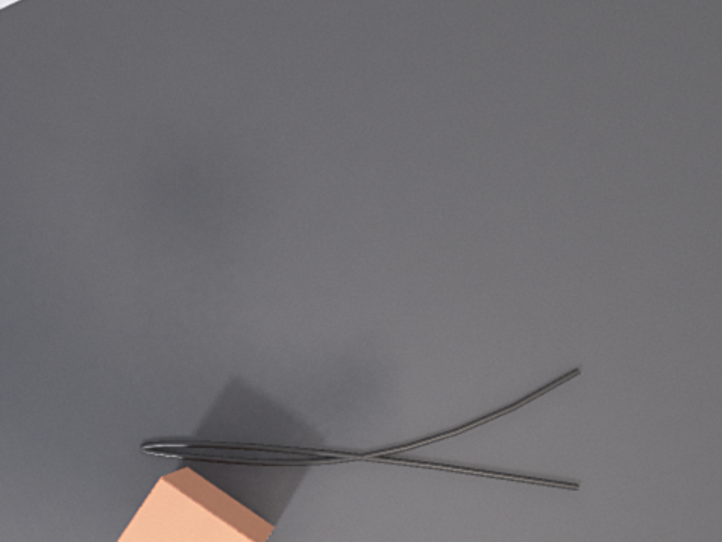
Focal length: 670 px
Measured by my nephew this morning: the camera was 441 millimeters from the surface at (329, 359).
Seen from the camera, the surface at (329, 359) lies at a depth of 441 millimeters.
